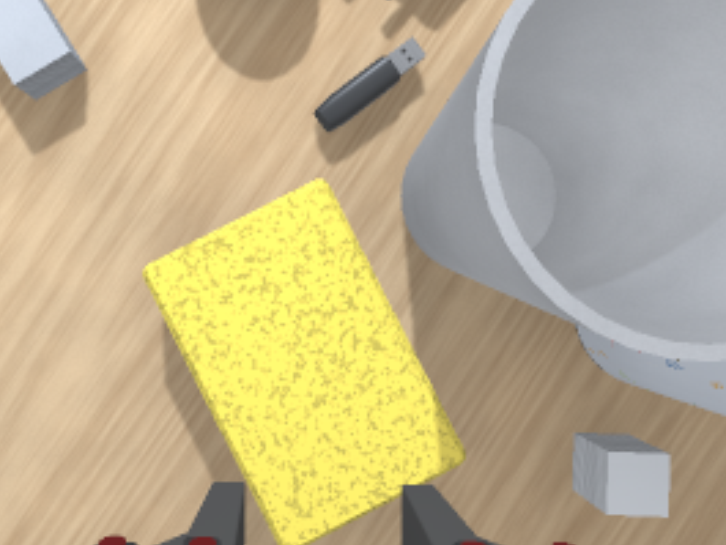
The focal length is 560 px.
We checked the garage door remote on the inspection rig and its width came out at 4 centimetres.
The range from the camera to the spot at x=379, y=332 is 17 centimetres.
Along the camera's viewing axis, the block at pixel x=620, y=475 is 20 centimetres out.
